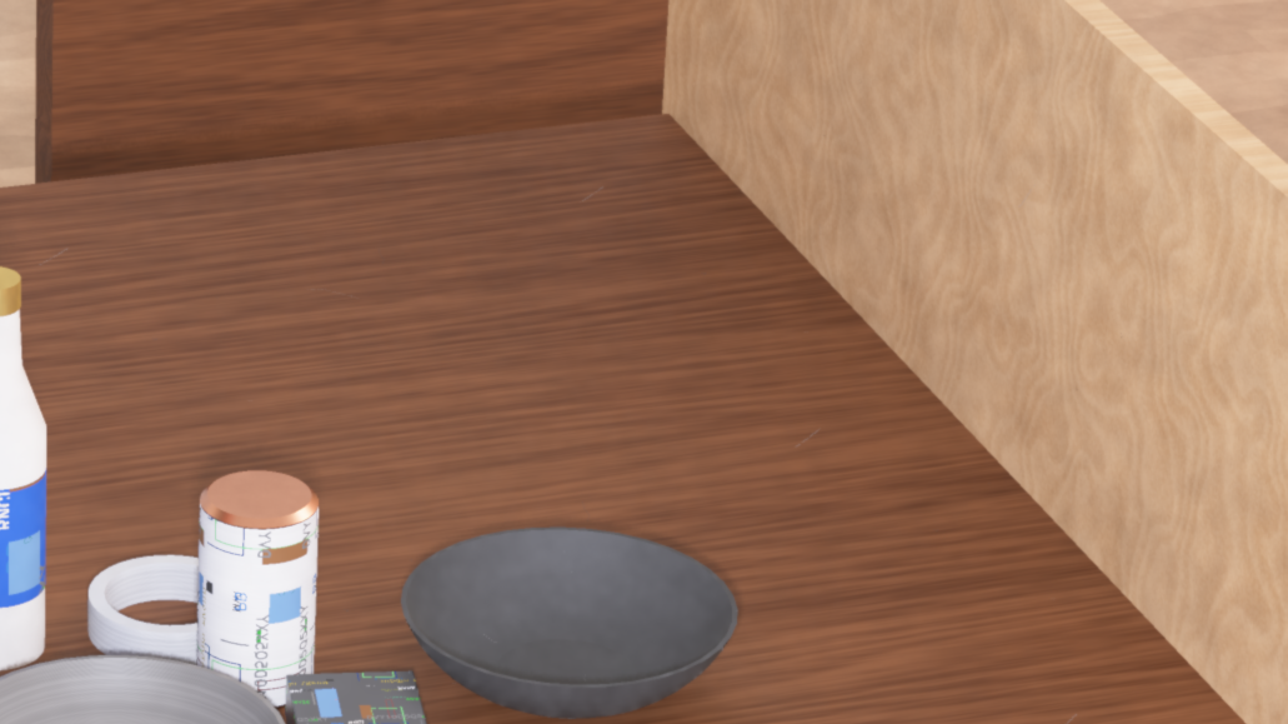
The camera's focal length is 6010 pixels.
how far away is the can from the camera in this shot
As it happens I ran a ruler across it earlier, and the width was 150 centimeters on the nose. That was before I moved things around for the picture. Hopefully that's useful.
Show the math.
150 centimeters can't be right, so I'll go by the picture.
Physical span ≈ 6.5 cm
Edge pixels: (198, 588), (314, 591)
Apparent span = √((314 - 198)² + (591 - 588)²) = 116 px
Depth = focal length · physical span / apparent span = 6010 · 6.5 / 116 = 336.8 cm
